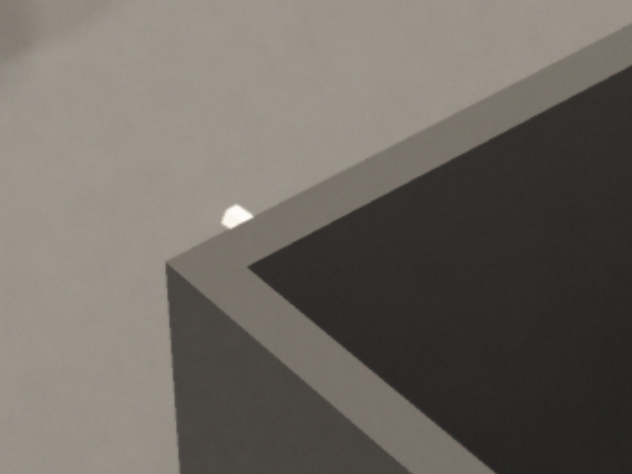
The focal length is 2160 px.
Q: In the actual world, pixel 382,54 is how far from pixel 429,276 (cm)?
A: 14.9
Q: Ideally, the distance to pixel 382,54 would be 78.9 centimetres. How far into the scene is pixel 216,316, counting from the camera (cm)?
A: 20.9
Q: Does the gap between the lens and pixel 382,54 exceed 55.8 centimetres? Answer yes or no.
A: No.
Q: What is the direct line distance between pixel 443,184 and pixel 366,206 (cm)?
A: 1.1
